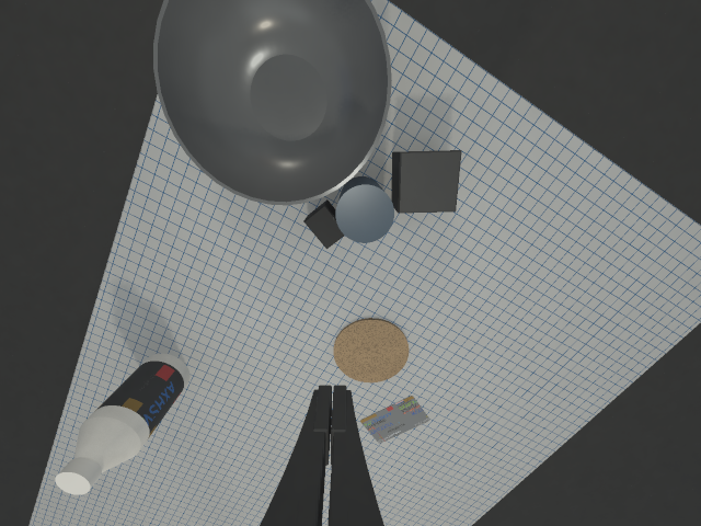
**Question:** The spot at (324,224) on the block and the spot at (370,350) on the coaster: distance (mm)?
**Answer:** Straight line: 181 mm.

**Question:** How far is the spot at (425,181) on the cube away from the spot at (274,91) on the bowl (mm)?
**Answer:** roughly 165 mm

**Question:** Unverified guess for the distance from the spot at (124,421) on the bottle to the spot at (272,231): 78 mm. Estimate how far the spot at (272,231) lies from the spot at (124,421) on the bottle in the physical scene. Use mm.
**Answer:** roughly 241 mm

